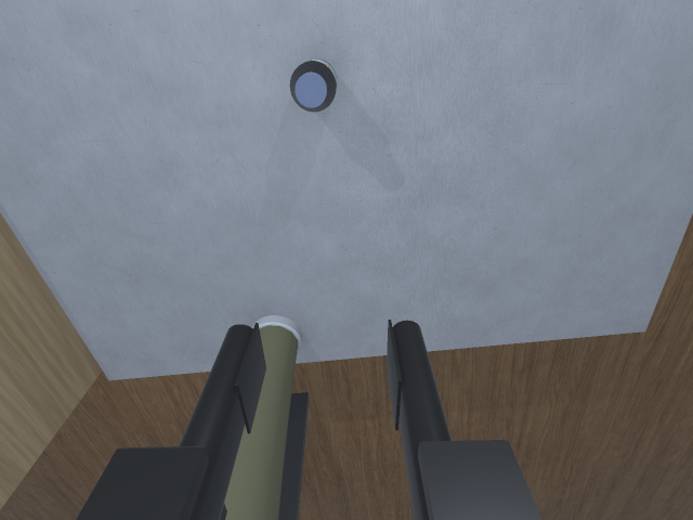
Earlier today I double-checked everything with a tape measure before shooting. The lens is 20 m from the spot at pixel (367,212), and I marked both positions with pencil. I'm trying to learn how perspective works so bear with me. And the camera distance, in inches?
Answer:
Roughly 20.4 inches. The 20 m figure must have the wrong number or unit.
